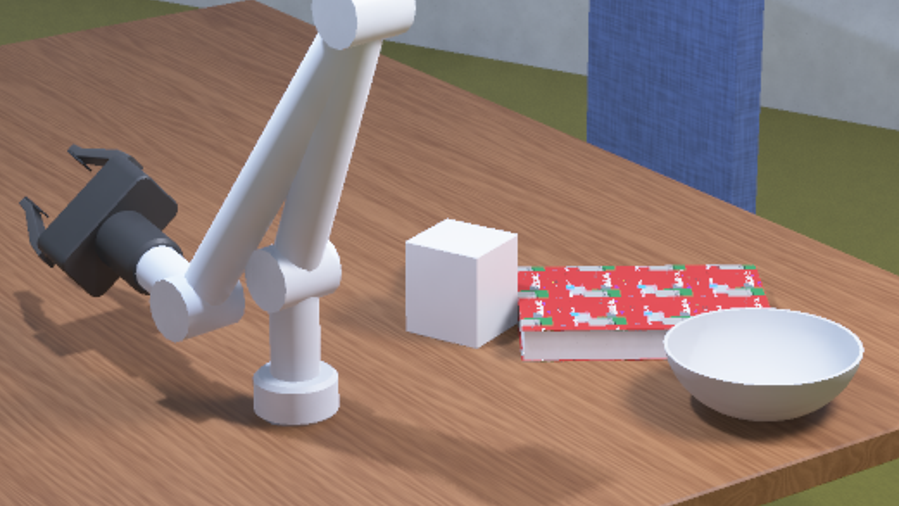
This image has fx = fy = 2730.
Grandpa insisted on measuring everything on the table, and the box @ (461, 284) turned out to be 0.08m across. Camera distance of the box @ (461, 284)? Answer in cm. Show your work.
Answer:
Actual size = 8.0 cm, as given
Opposite edges: (406, 284), (516, 284)
Size in the image = 516 − 406 = 110 px
Distance = focal length × actual size / size in the image = 2730 × 8.0 / 110 = 198.5 cm
